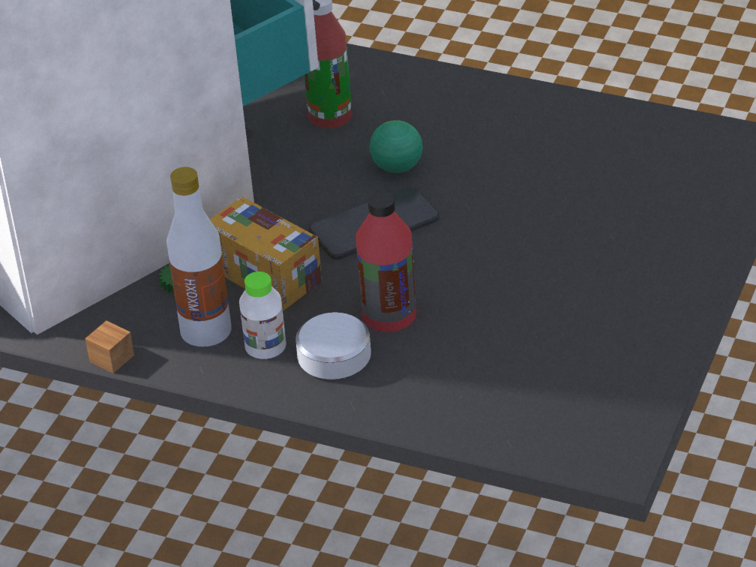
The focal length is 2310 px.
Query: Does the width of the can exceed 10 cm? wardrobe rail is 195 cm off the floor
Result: no
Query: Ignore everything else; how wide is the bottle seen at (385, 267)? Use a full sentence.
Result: In reality, the bottle seen at (385, 267) is 6 cm wide.
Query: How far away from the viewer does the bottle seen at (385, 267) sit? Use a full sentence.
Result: The bottle seen at (385, 267) has a depth from the camera of 265 cm.
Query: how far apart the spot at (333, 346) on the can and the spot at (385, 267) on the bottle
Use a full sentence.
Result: A straight line from the spot at (333, 346) on the can to the spot at (385, 267) on the bottle would be 11 cm long.
